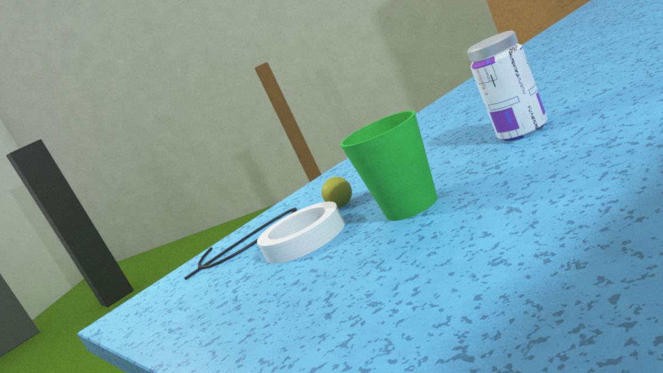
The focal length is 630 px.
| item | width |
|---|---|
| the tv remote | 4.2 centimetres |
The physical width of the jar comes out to 6.2 centimetres.
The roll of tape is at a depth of 70.3 centimetres.
